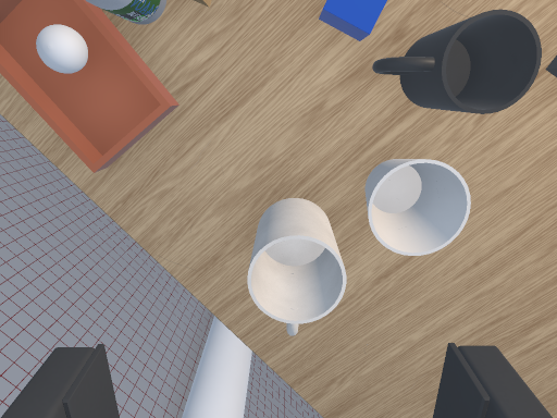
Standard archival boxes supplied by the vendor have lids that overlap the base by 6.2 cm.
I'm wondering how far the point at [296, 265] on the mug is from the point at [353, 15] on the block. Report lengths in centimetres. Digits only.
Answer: 24.6
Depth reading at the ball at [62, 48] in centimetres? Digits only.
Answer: 30.9
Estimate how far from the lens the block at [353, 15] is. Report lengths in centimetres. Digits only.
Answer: 29.4
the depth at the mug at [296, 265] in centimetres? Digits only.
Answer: 40.5
